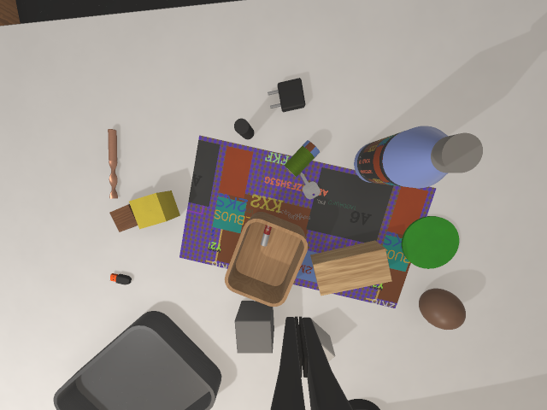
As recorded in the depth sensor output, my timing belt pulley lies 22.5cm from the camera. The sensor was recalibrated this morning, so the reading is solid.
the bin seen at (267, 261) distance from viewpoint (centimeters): 36.3
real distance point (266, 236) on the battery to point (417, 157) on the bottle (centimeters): 22.5
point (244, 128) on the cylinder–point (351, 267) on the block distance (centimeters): 24.7
